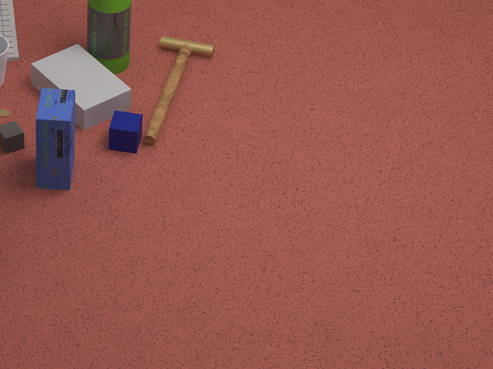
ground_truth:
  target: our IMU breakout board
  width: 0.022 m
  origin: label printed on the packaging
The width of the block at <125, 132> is 0.06 m.
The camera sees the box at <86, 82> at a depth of 3.52 m.
